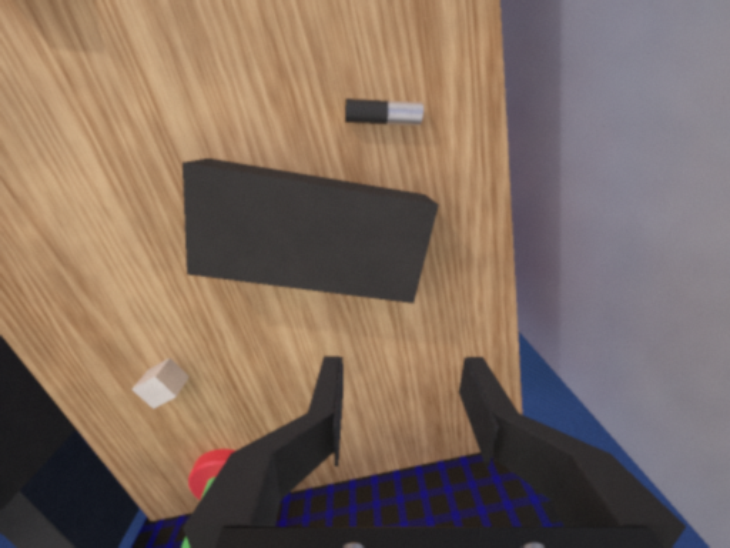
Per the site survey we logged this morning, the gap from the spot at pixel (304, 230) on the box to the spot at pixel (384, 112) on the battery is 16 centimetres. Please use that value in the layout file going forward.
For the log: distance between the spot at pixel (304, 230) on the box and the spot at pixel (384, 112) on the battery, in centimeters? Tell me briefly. I get 16 centimeters.
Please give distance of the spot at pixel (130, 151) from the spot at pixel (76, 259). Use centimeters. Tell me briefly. It comes to 17.1 centimeters.
